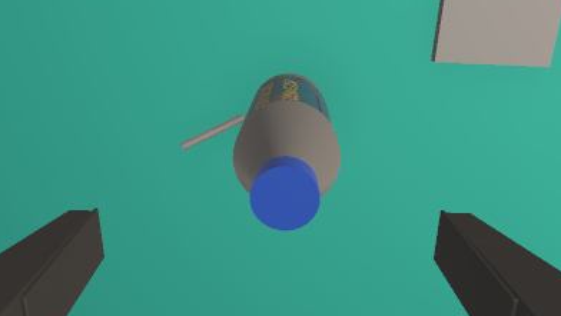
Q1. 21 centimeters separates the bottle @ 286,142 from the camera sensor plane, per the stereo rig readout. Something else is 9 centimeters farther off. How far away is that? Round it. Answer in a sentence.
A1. That would be 30 centimeters.

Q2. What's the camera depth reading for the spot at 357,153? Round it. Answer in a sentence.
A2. The spot at 357,153 has a depth from the camera of 36 centimeters.

